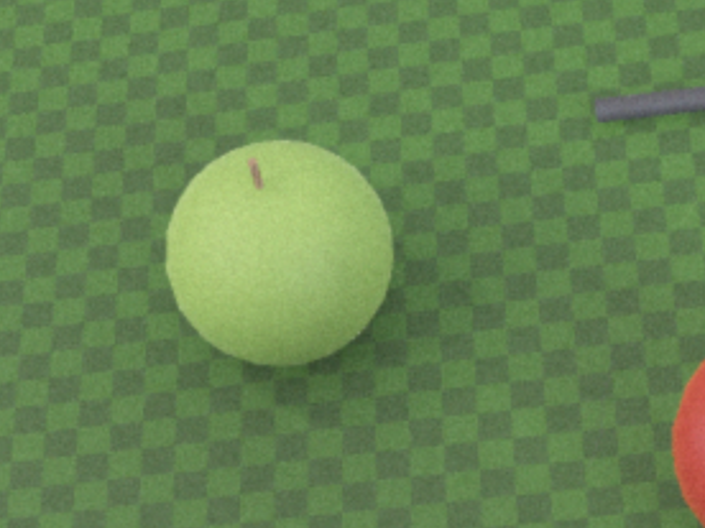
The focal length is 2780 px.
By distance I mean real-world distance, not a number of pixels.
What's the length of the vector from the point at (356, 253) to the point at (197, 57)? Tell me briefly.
Straight line: 133 millimeters.
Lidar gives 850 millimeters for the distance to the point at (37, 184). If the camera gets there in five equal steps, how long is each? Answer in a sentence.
It works out to 170 millimeters.
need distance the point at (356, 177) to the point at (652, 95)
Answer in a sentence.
I get 105 millimeters.
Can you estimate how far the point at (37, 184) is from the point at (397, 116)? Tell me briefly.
Straight line: 112 millimeters.
